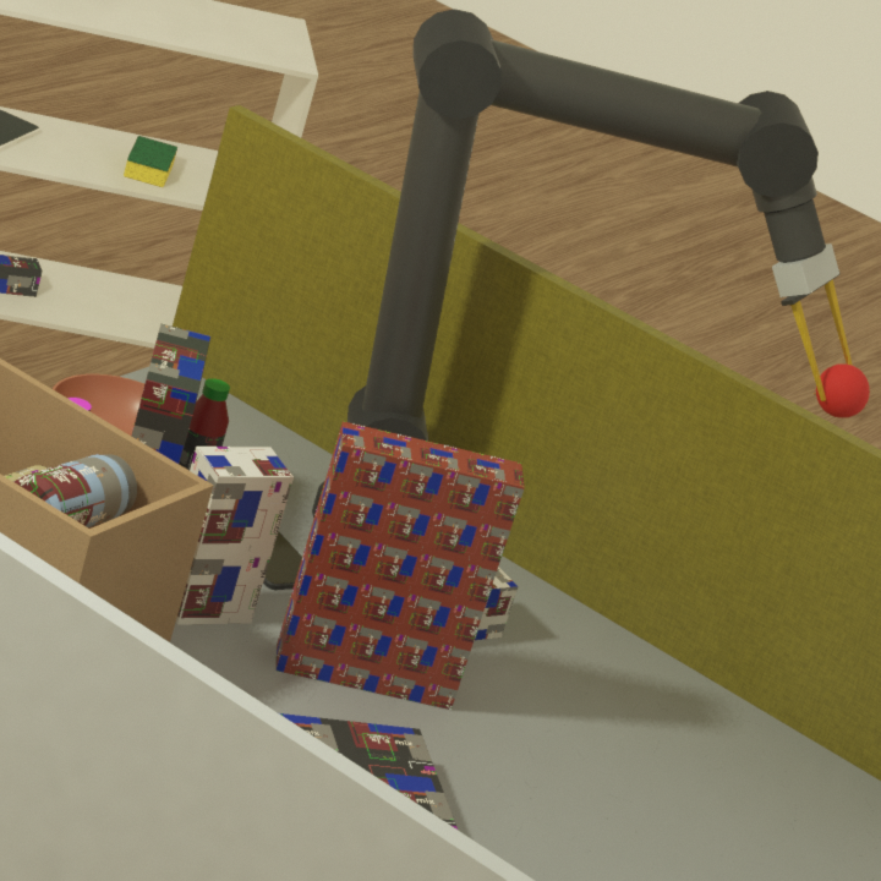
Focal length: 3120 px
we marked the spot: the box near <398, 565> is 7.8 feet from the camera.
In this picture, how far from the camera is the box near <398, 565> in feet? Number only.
7.8
